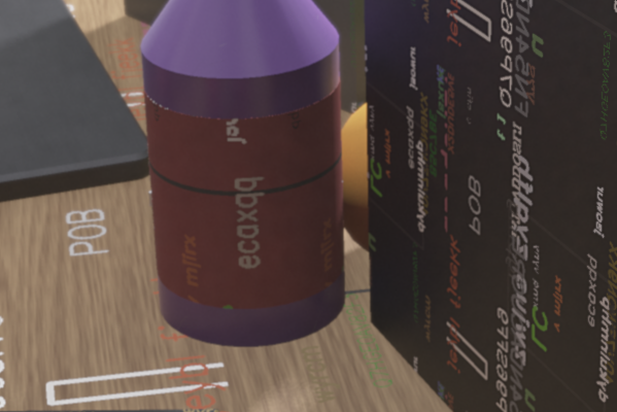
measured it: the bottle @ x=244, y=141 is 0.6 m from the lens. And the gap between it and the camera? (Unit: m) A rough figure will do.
0.6 m
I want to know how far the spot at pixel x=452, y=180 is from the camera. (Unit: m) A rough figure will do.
About 0.56 m
